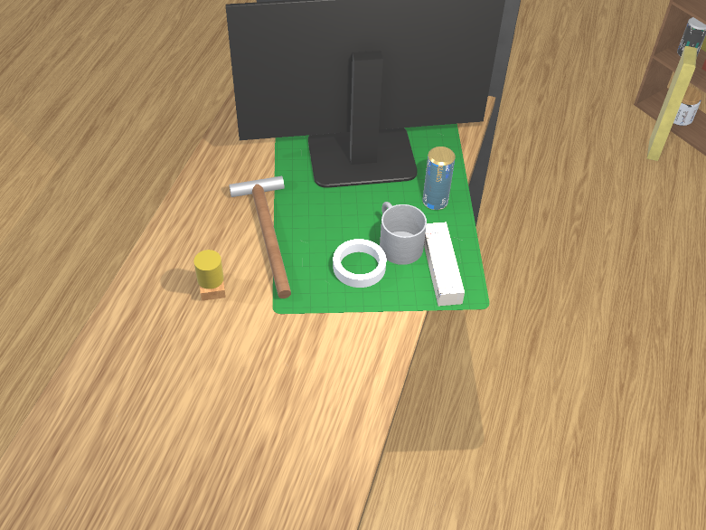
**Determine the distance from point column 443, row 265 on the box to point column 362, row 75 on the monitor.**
Approx. 0.4 m

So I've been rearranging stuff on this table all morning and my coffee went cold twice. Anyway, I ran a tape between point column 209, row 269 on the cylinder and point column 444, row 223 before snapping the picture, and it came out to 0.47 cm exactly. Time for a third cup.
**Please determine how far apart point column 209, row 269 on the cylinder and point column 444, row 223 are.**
Roughly 0.47 m. The 0.47 cm figure must have the wrong number or unit.

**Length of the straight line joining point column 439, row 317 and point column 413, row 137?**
Approx. 0.66 m

